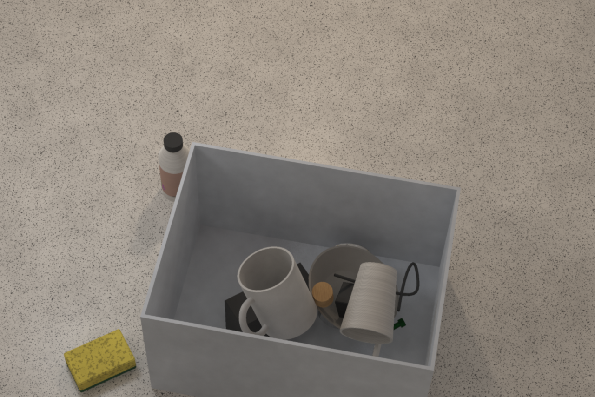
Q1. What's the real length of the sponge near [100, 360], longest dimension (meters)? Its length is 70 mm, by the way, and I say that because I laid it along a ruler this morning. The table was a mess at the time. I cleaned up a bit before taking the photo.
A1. 0.07 m

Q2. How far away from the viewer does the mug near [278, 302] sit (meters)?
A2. 1.35 m

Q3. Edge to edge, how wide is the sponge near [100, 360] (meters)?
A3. 0.05 m

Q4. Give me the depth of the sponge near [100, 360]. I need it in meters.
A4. 1.45 m

